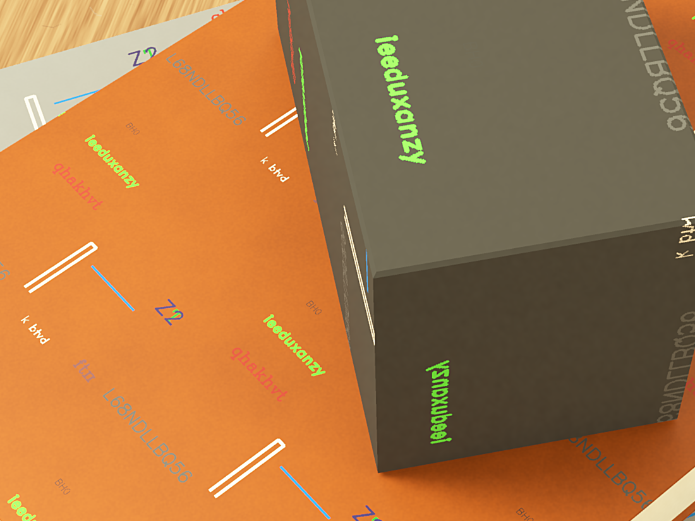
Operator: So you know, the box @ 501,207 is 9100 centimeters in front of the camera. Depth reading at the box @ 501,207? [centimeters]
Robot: About 32.9 centimeters, going by the photo. Is 9100 centimeters a typo?
